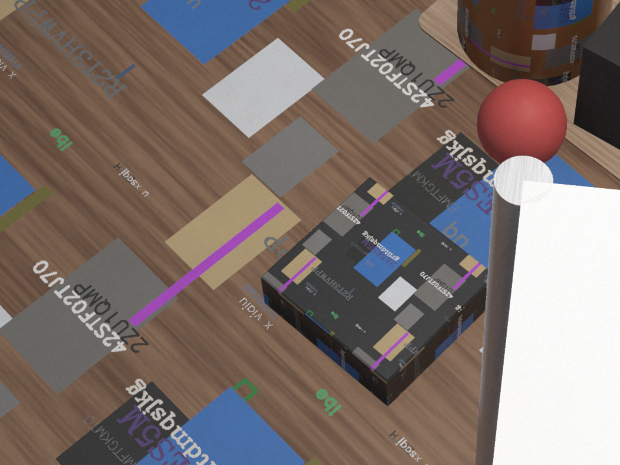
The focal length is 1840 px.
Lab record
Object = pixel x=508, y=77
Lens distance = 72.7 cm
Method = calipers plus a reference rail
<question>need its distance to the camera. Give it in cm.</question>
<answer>72.7</answer>
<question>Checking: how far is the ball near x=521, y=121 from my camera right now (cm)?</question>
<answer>68.8</answer>
